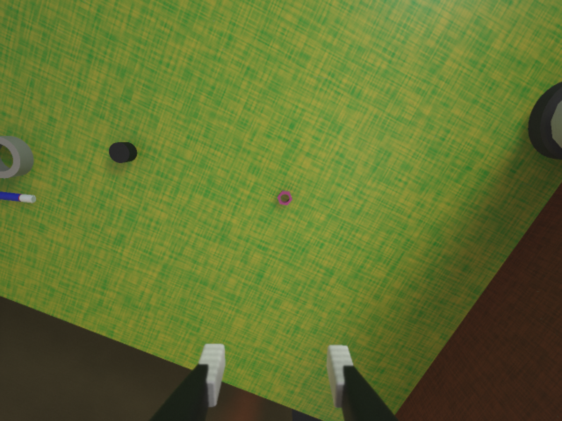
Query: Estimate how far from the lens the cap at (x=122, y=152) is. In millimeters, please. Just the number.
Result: 337
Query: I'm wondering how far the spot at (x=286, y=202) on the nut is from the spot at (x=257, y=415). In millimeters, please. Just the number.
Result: 693
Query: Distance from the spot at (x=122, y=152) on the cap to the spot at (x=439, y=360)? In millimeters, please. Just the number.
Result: 496
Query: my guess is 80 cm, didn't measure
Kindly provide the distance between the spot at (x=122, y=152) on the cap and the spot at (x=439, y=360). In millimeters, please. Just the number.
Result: 496
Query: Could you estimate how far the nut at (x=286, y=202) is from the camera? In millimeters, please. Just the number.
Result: 364
